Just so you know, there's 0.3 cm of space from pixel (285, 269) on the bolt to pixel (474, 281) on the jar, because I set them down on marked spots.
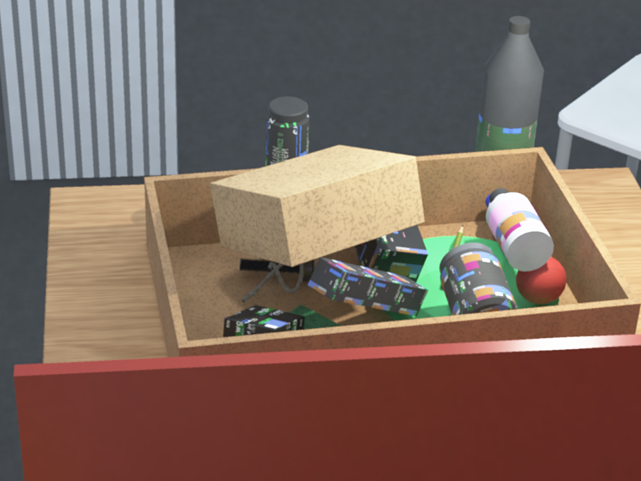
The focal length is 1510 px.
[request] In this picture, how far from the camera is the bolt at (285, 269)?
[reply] ~2.15 m
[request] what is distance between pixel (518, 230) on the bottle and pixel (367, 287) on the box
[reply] ~0.23 m
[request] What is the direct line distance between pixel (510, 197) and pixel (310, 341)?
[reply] ~0.4 m
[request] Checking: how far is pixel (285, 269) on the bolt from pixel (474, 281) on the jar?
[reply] 0.3 cm can't be right. It looks like about 0.3 m.
